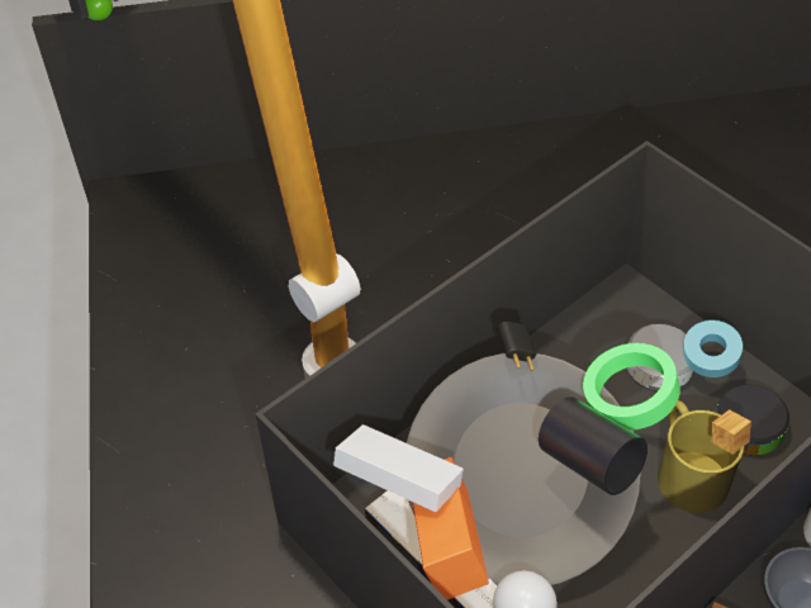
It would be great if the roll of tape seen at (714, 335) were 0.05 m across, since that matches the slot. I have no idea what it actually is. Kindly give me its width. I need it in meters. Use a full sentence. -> For the roll of tape seen at (714, 335), the width is 0.07 m.
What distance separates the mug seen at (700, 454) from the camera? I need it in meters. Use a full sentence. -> The mug seen at (700, 454) has a depth from the camera of 1.43 m.
